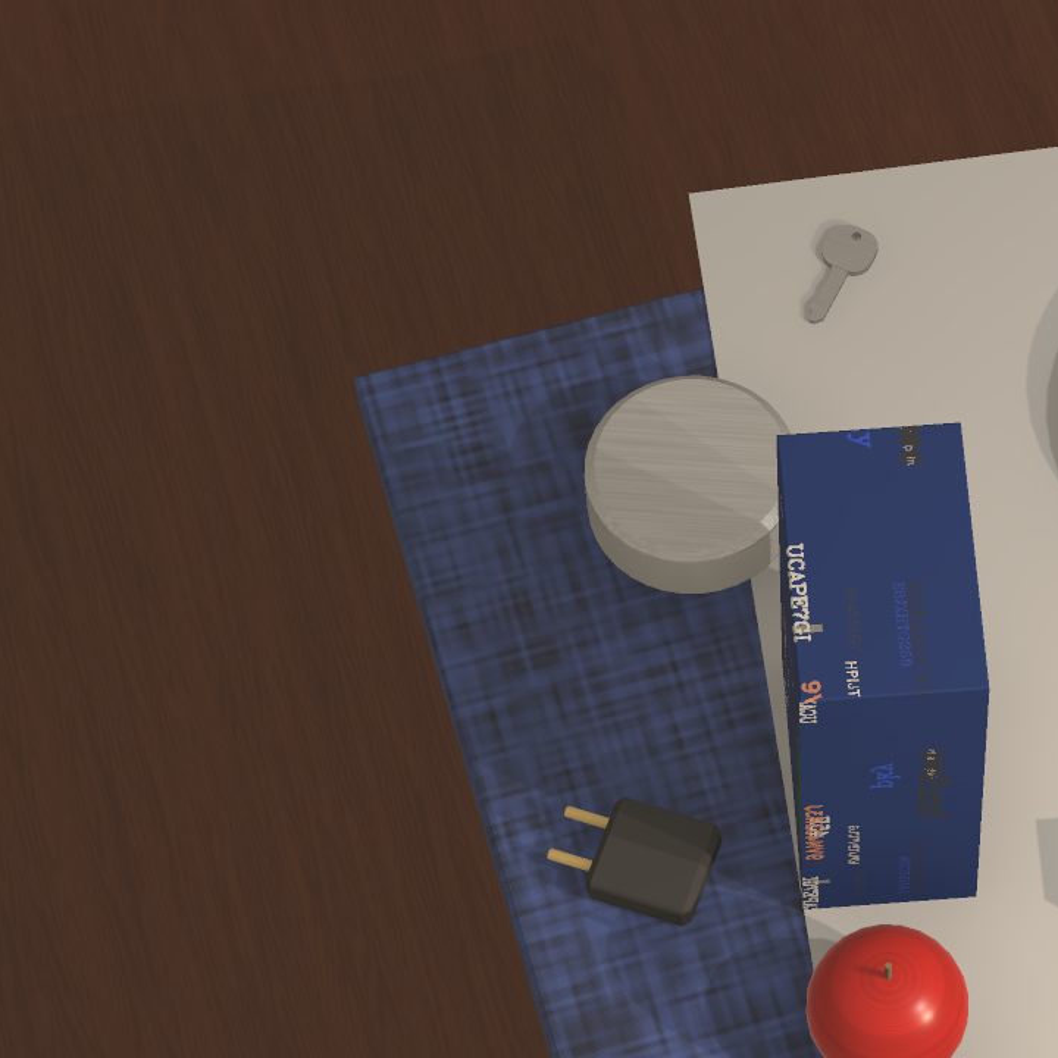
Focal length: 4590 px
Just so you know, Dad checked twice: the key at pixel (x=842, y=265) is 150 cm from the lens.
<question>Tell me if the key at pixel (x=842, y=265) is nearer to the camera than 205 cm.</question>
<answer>yes</answer>
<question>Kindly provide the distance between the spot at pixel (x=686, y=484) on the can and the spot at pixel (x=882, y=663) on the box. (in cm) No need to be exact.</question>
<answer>about 18 cm</answer>
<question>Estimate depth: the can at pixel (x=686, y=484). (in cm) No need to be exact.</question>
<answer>about 143 cm</answer>
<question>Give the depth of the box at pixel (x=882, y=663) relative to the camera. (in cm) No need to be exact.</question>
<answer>about 127 cm</answer>
